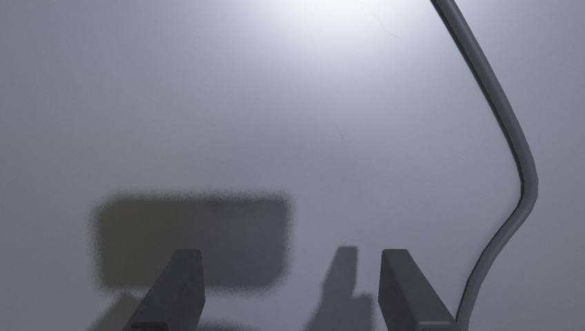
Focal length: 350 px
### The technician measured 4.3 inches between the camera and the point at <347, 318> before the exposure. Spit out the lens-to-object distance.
4.3 inches.

